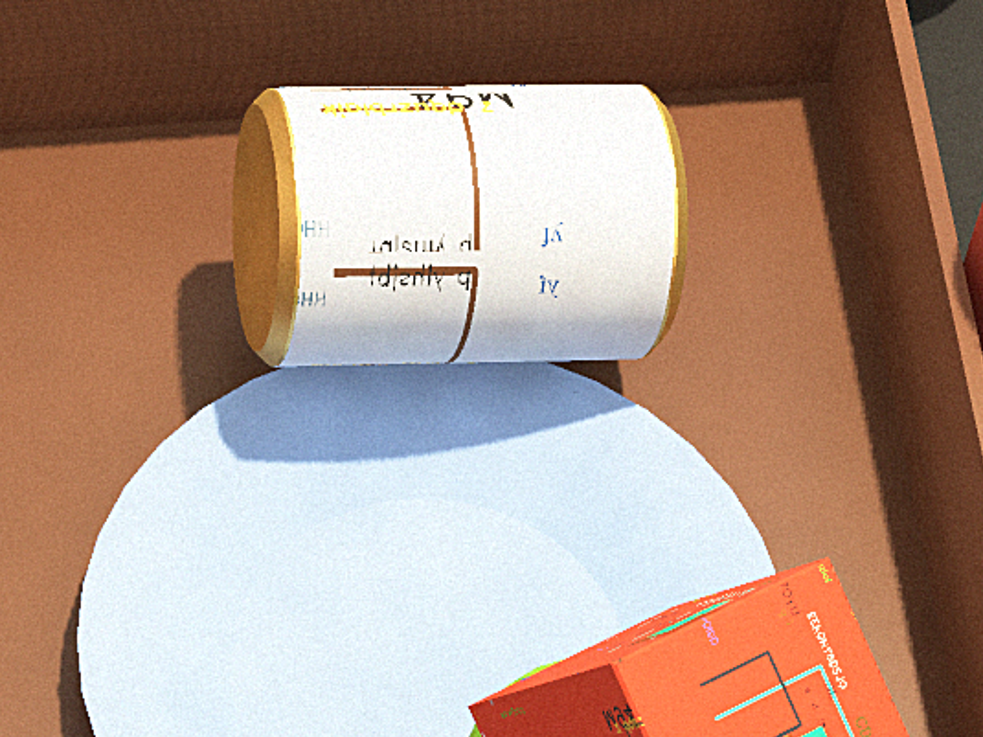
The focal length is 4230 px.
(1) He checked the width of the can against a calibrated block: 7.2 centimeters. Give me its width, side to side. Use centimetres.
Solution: 7.2 centimeters
